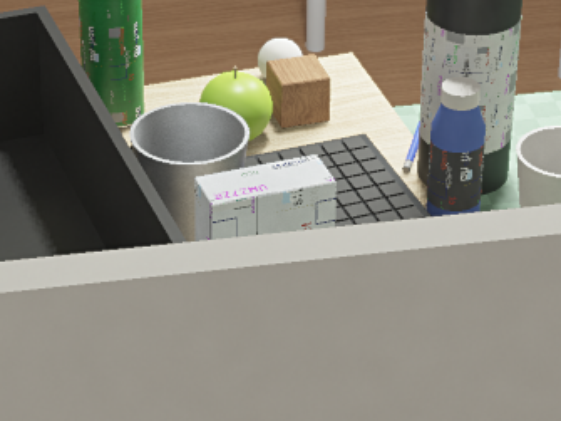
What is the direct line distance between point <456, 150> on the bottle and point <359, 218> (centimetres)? 9.4 cm
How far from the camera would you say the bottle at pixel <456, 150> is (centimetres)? 175.5 cm
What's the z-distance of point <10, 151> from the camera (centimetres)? 187.7 cm
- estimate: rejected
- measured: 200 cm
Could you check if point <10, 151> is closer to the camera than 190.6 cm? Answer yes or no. No
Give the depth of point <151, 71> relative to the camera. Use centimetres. 352.3 cm
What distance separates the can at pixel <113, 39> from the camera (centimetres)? 198.3 cm
